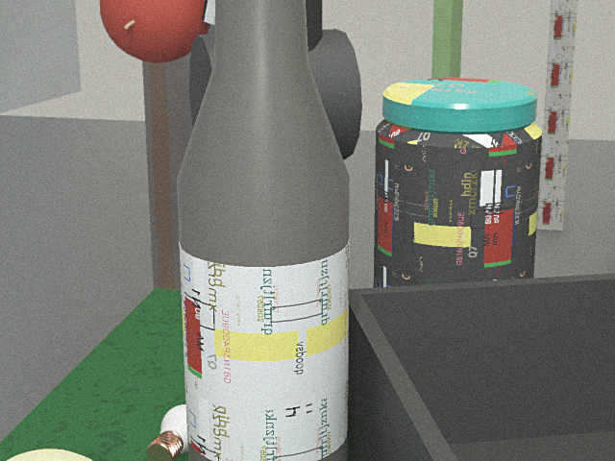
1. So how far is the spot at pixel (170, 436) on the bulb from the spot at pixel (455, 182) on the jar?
approximately 18.1 centimetres
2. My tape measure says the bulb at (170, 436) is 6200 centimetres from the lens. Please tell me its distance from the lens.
6200 centimetres can't be right. It looks like about 46.4 centimetres.
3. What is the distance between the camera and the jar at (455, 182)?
approximately 53.1 centimetres
